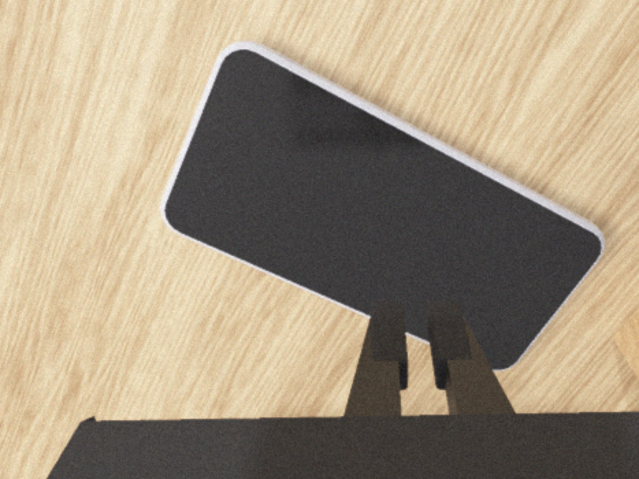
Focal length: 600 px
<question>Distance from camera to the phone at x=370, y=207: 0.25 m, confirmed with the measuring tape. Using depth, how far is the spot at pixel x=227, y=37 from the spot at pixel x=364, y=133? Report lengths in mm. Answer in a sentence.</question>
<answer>Between the spot at pixel x=227, y=37 and the spot at pixel x=364, y=133, the distance is 62 mm.</answer>
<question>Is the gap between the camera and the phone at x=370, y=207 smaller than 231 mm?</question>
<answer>No.</answer>
